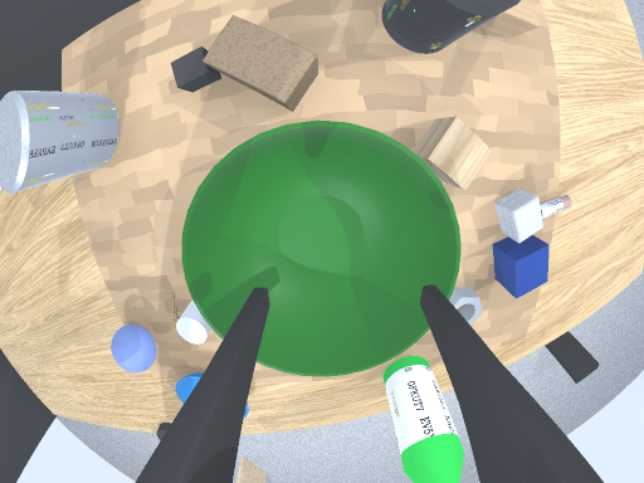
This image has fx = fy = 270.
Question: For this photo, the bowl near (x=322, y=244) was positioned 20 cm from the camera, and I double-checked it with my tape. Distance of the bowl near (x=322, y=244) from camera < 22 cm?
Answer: yep

